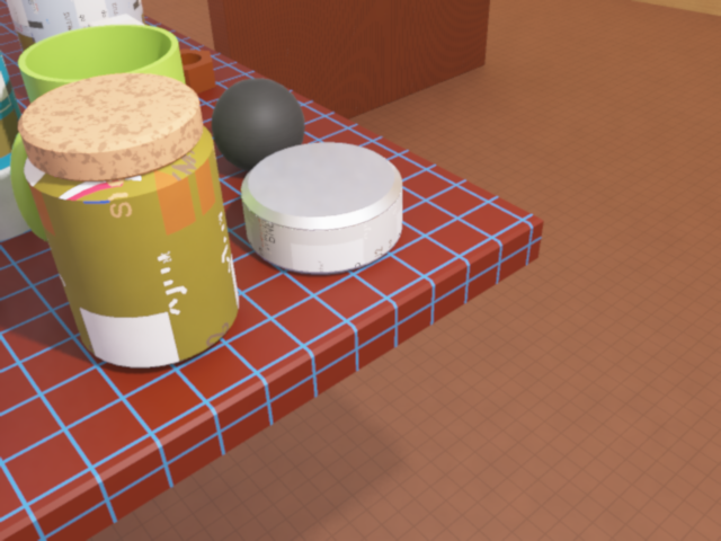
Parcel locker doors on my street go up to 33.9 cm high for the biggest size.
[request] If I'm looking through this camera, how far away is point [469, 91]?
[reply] 214.1 cm
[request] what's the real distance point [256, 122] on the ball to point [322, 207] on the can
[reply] 9 cm
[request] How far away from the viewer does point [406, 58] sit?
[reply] 204.9 cm
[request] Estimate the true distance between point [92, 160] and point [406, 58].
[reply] 188.2 cm
